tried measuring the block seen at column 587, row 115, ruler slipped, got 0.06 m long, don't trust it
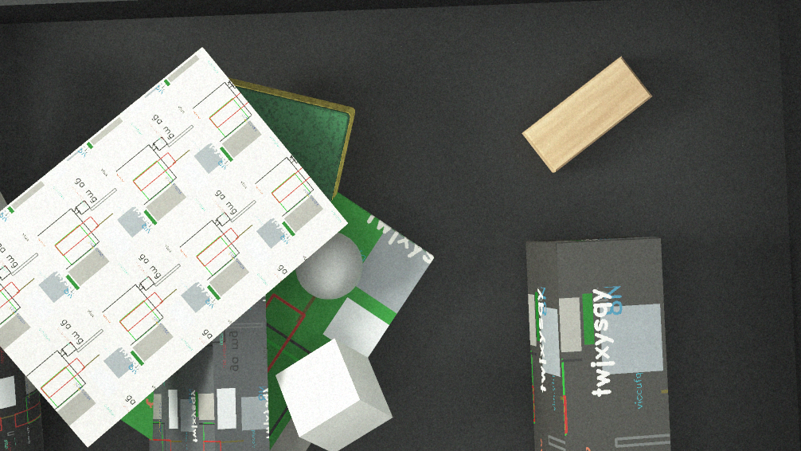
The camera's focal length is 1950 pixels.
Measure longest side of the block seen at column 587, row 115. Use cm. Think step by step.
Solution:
Distance ~ 127.5 cm
Edge pixels: (537, 153), (636, 76)
Size in the image = sqrt((636 - 537)**2 + (153 - 76)**2) = 125 px
True size = distance * size in the image / focal length = 127.5 * 125 / 1950 = 8.2 cm
